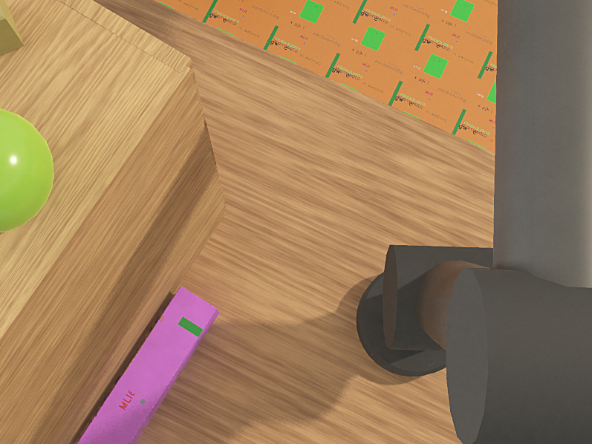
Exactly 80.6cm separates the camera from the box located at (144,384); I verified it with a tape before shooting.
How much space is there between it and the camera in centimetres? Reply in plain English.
That's given as 80.6 cm.

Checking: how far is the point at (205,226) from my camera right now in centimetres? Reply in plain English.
Depth: 83.1 cm.

